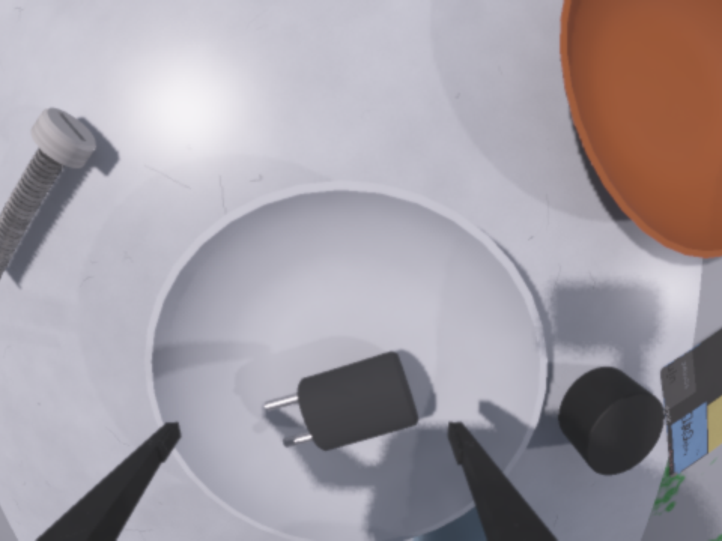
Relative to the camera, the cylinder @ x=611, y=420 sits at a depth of 15.9 centimetres.
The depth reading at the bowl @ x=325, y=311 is 17.9 centimetres.
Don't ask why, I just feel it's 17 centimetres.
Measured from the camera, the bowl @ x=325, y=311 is 17.9 centimetres away.
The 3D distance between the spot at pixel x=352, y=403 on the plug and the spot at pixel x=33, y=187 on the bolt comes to 16.3 centimetres.
